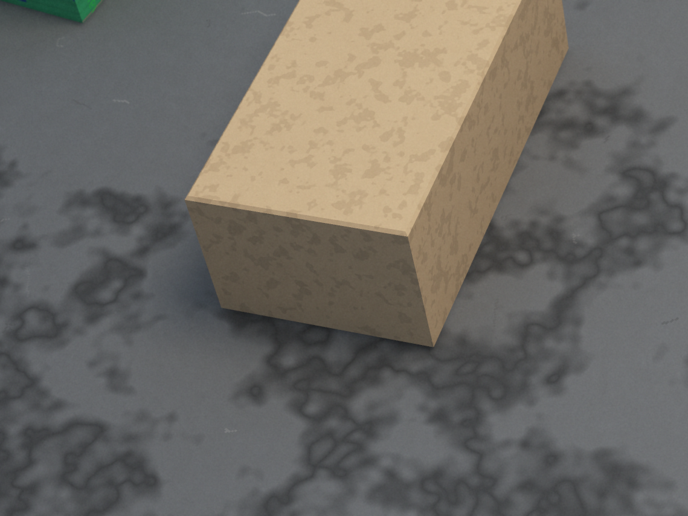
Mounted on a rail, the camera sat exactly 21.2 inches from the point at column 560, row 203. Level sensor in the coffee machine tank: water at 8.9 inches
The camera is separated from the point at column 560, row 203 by 21.2 inches.
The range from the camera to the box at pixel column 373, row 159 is 19.8 inches.
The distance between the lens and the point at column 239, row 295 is 20.8 inches.
